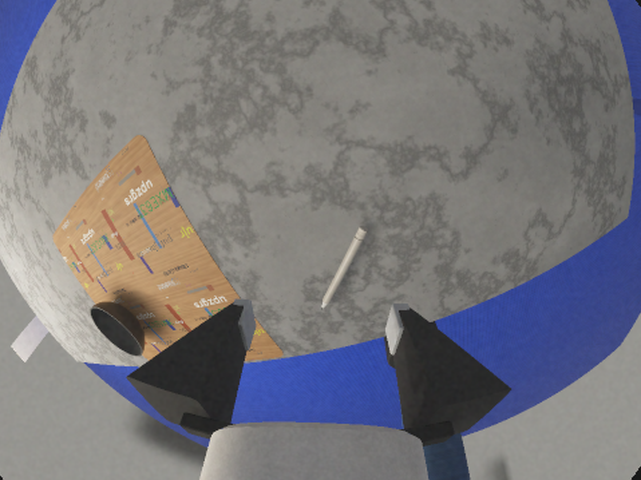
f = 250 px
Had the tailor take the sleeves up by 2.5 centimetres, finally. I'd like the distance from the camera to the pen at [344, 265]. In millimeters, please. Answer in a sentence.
It's roughly 263 millimeters from the lens.

